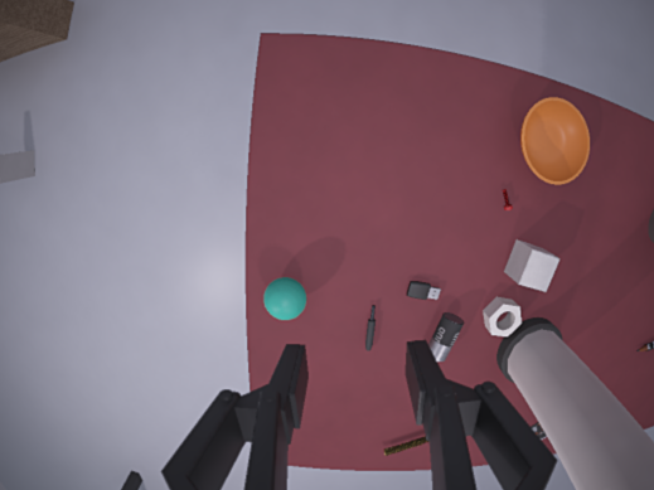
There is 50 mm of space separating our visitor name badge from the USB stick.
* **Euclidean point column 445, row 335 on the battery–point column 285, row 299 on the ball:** 172 mm
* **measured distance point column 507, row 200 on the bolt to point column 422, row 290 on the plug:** 128 mm
